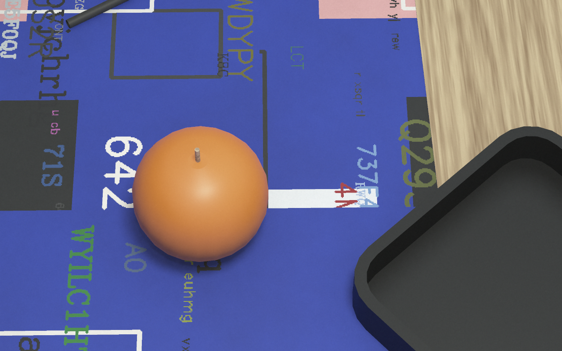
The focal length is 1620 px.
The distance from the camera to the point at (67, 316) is 33.5 in.
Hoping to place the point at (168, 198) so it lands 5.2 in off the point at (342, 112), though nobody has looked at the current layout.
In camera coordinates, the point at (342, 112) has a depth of 36.2 in.
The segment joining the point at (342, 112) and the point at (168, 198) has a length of 5.6 in.
